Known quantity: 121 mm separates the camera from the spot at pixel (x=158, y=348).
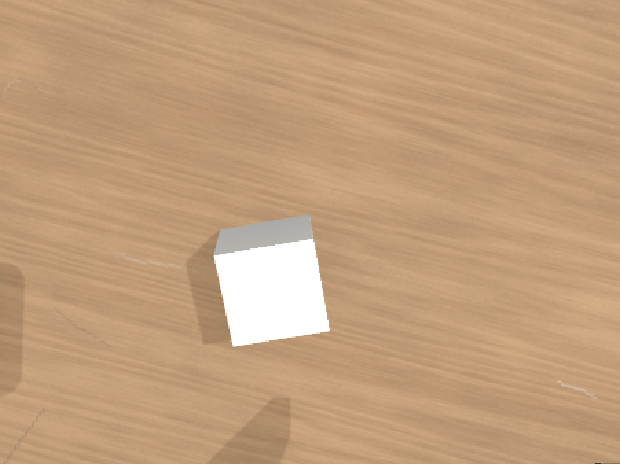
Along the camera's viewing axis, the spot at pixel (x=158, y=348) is 121 mm out.
